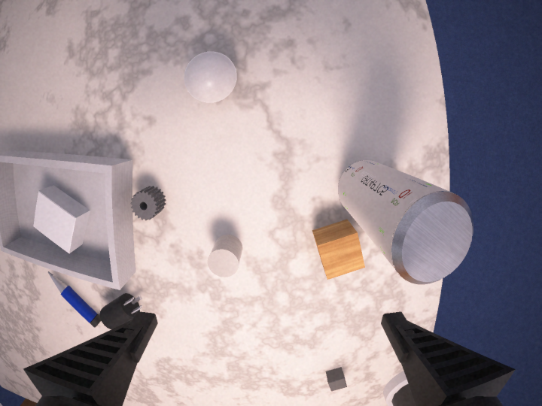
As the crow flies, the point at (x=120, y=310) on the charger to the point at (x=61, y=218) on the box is 0.118 meters.
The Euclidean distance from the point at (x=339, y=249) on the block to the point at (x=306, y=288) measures 0.075 meters.
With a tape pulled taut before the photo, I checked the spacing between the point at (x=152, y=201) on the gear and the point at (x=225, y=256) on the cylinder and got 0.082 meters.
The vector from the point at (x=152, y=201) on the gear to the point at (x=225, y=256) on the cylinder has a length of 0.082 meters.
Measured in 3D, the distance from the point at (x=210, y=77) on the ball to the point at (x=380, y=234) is 0.159 meters.
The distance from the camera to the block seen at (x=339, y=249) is 0.232 meters.
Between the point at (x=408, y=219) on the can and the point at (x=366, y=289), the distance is 0.187 meters.
